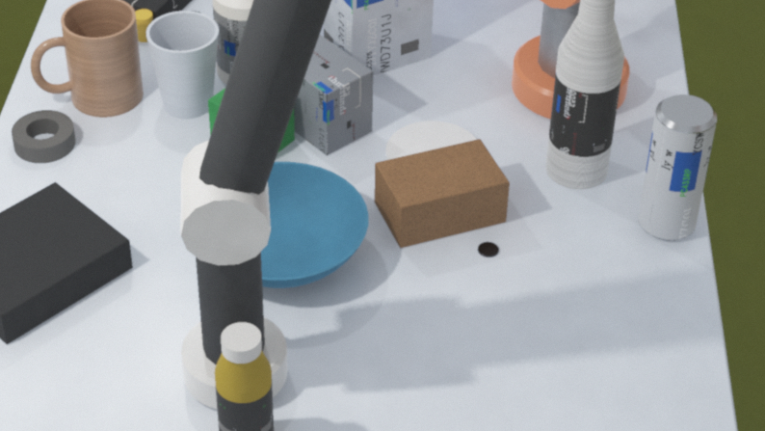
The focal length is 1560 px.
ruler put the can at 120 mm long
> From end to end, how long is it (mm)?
120 mm
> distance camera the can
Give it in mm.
1191 mm
